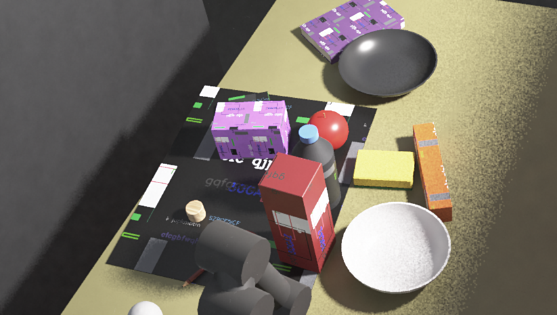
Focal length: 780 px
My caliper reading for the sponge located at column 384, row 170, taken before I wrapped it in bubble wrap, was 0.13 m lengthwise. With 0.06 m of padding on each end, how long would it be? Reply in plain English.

Going by the figure you gave, it's 0.25 m.

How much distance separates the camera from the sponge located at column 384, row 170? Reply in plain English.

The sponge located at column 384, row 170 is at a depth of 1.717 m.

